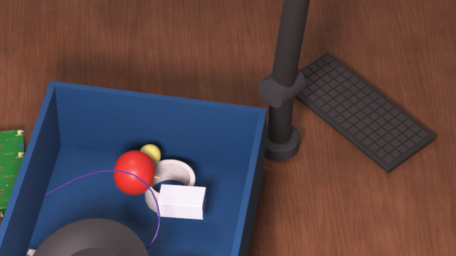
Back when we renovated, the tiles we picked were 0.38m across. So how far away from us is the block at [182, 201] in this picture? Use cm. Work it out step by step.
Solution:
Physical size ≈ 8.4 cm
Endpoints: (158, 200), (205, 203)
Size in the image = √((205 - 158)² + (203 - 200)²) = 47 px
Focal length ≈ 1470 px
Depth = focal length × physical size / size in the image = 1470 × 8.4 / 47 = 262.7 cm
